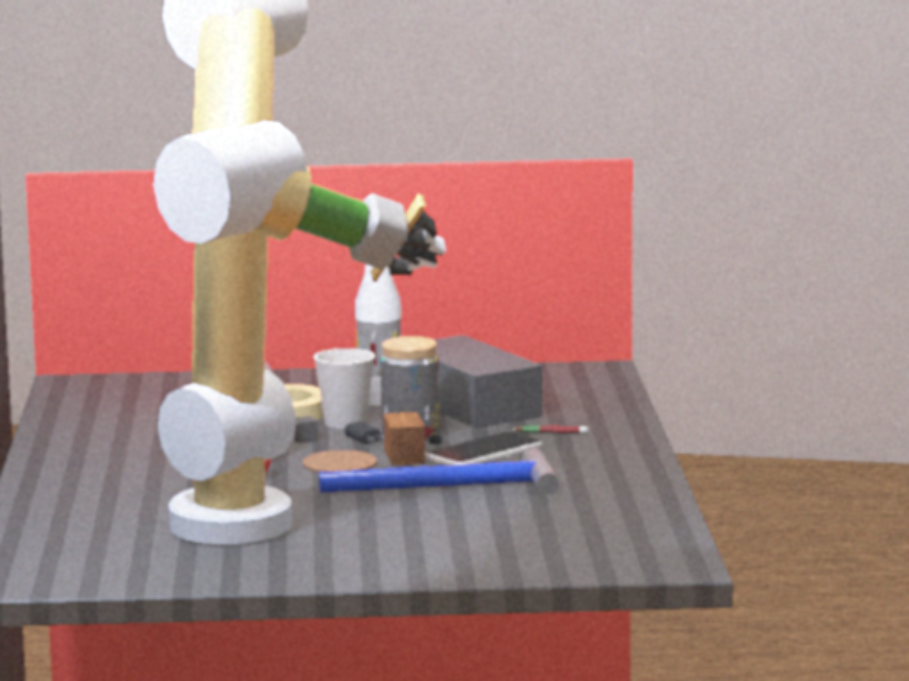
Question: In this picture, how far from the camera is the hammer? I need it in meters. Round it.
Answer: Roughly 3.5 metres from the viewpoint.

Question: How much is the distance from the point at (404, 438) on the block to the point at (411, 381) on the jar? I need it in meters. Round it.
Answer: Somewhere around 0.1 metres.

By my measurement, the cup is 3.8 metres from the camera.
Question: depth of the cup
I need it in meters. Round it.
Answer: It's 3.8 metres, as stated.

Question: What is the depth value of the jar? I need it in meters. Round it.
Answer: Depth: 3.7 metres.

